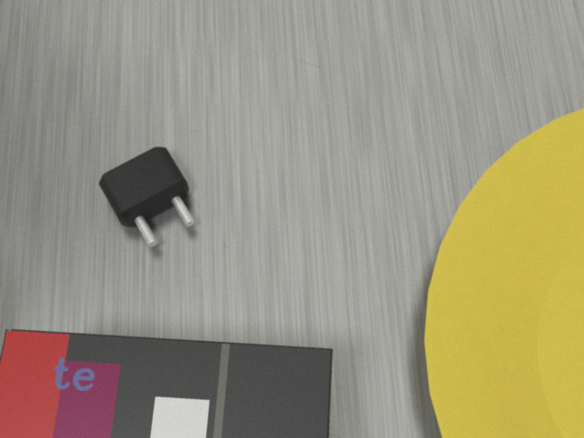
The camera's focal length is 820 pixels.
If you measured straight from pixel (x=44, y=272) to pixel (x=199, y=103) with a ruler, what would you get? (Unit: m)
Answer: roughly 0.11m
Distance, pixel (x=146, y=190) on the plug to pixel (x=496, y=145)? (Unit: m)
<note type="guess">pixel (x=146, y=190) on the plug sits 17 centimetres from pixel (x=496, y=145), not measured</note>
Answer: roughly 0.169m
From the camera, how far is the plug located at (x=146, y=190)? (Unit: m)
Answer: roughly 0.368m
